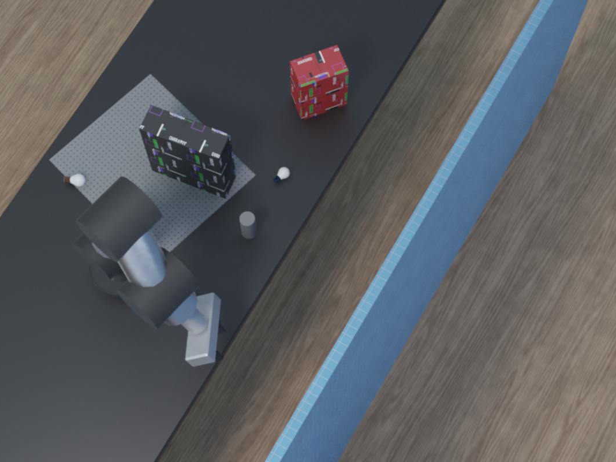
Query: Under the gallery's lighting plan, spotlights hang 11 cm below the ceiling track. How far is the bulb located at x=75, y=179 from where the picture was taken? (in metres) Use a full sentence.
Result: The camera is separated from the bulb located at x=75, y=179 by 2.63 m.
